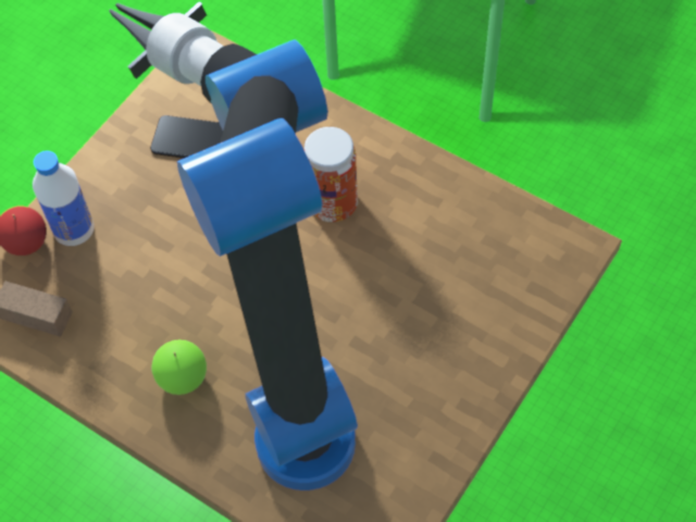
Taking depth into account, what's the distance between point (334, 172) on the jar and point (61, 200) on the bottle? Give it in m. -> 0.36 meters
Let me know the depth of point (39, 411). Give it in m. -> 2.59 meters
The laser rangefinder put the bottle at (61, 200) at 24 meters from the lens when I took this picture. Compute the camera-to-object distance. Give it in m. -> 24 meters can't be right. It looks like about 1.66 meters.
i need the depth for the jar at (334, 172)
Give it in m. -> 1.65 meters
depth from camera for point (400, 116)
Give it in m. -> 2.94 meters
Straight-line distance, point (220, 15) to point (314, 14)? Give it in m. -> 0.24 meters
